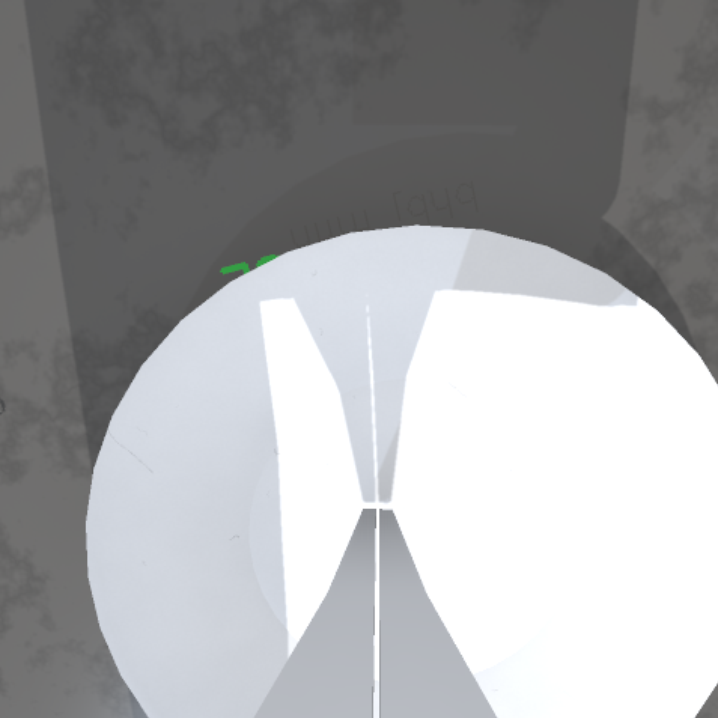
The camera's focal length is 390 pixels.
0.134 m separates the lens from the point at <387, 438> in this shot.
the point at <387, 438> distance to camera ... 0.134 m
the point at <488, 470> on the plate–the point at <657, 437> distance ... 0.052 m
